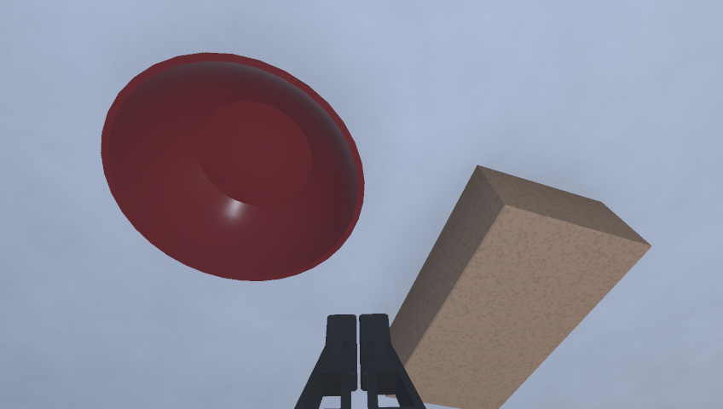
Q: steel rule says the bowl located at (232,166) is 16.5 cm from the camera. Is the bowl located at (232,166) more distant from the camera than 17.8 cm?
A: no
